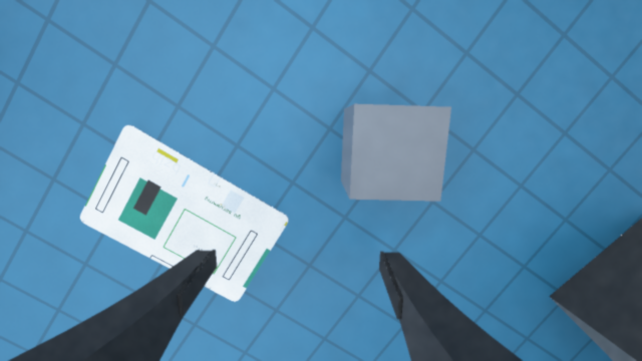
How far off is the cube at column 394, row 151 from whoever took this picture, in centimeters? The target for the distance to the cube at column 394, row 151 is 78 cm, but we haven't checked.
10 cm
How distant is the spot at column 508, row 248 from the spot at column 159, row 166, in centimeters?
17.6 cm
